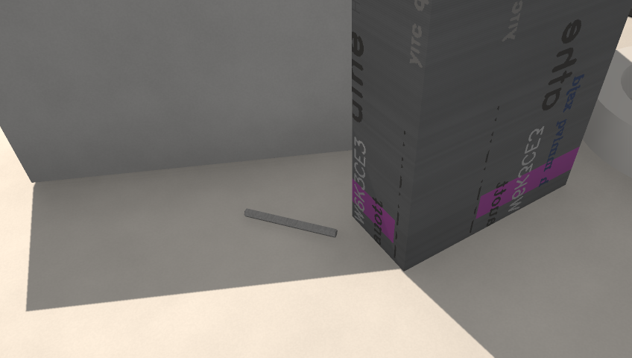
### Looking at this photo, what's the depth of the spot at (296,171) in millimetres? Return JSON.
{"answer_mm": 248}

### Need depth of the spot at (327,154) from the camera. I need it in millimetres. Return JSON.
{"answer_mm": 257}

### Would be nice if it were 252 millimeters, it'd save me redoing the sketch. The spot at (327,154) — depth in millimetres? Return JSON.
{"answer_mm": 257}

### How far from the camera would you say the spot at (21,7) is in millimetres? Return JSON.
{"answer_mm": 193}

